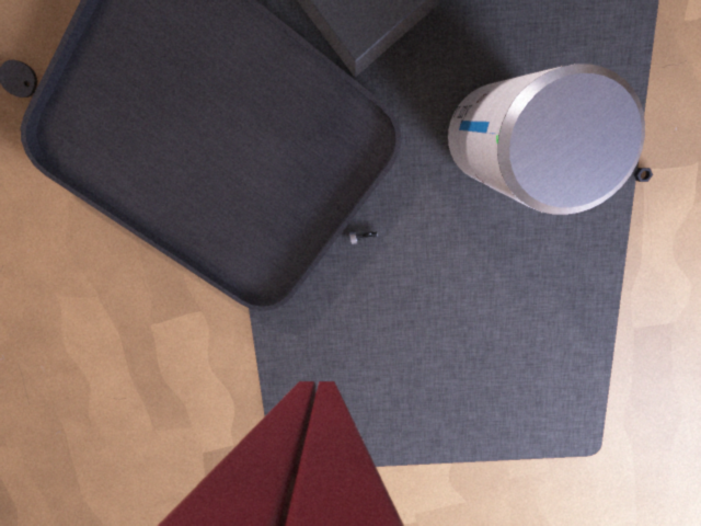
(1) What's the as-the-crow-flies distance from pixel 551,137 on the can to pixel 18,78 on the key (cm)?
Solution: 33.9 centimetres
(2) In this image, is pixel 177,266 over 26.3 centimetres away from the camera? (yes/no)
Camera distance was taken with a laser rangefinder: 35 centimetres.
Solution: yes
